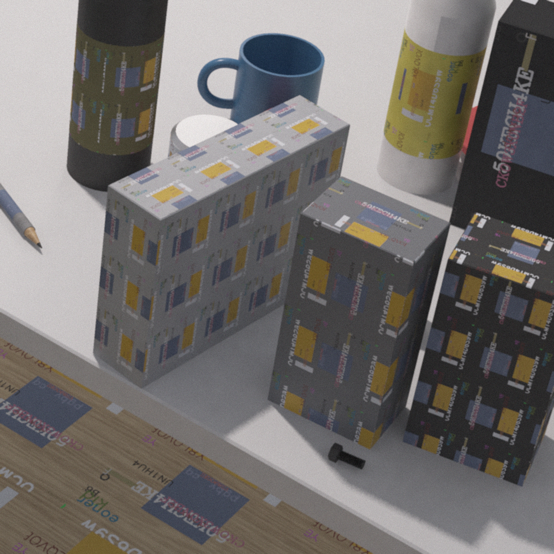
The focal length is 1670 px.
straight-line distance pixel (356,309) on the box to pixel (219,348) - 0.17 m
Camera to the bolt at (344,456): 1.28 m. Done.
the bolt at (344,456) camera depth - 1.28 m
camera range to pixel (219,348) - 1.38 m
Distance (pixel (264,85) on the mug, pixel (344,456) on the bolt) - 0.45 m
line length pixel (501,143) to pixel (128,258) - 0.4 m
